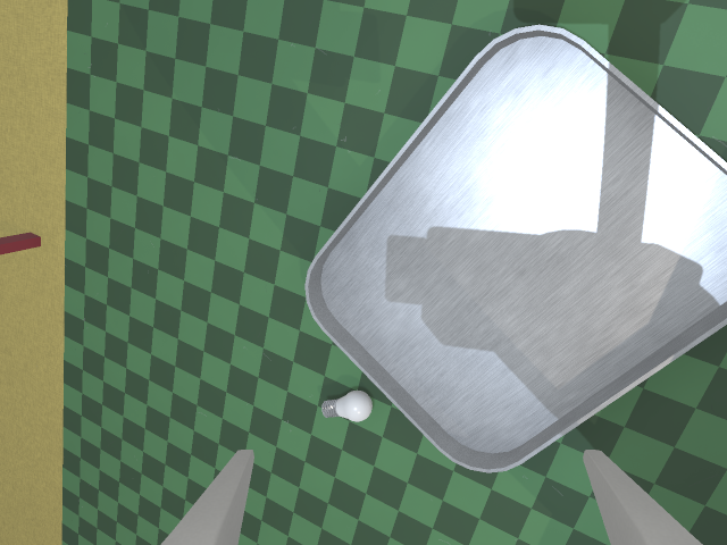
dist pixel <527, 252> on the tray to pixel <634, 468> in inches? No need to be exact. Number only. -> 6
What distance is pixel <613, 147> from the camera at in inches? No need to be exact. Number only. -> 12
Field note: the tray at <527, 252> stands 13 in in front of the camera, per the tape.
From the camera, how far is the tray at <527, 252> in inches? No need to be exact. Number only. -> 13
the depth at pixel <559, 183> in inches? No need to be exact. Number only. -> 12
